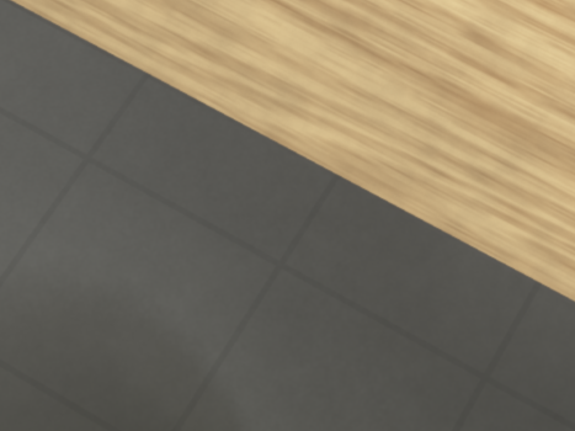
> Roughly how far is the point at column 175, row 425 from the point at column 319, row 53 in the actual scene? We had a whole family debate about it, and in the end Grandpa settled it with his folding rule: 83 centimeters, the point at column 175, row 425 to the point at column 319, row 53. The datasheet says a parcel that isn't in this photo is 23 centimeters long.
83 centimeters
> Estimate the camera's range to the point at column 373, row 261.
About 29 centimeters
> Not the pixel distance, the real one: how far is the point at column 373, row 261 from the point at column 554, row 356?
About 4 centimeters
